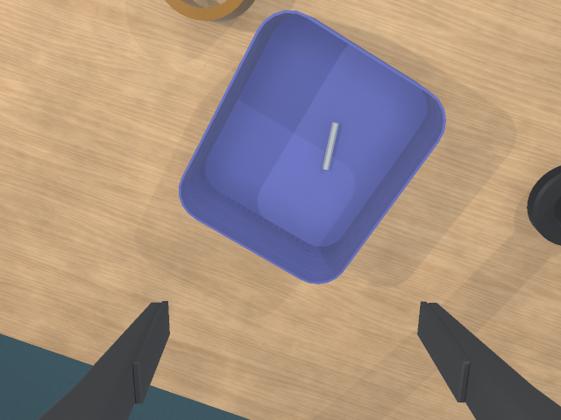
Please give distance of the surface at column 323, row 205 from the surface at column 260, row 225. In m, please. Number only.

0.076

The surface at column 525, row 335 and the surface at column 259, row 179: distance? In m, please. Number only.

0.372

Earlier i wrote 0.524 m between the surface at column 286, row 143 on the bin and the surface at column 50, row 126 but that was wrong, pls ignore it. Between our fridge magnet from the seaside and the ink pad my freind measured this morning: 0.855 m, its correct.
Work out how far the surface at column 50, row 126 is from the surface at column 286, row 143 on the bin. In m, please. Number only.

0.28

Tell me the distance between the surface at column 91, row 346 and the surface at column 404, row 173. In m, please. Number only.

0.497

